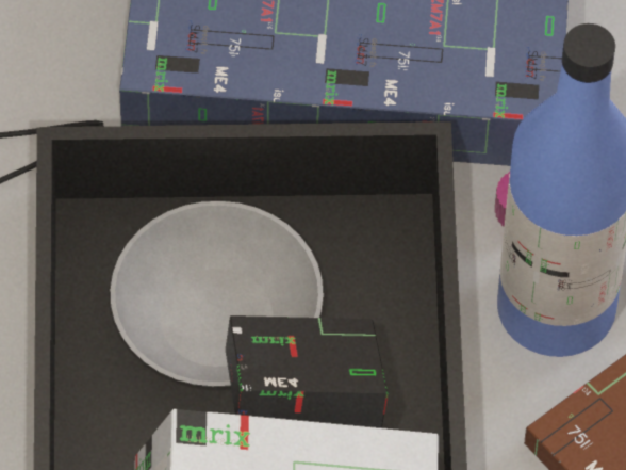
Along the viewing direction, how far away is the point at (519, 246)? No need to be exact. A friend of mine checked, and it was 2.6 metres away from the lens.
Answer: 2.6 metres
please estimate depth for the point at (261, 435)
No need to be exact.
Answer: 2.5 metres
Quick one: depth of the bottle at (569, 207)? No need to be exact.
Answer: 2.5 metres
